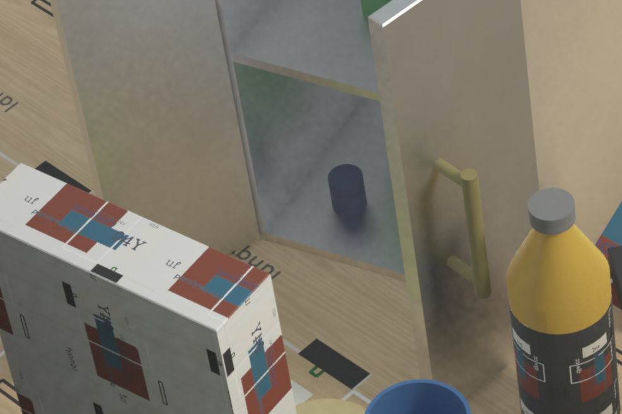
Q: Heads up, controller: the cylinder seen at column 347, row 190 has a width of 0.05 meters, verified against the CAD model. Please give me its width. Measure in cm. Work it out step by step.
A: Real span = 5.0 cm, as given
So the width is 5.0 cm.
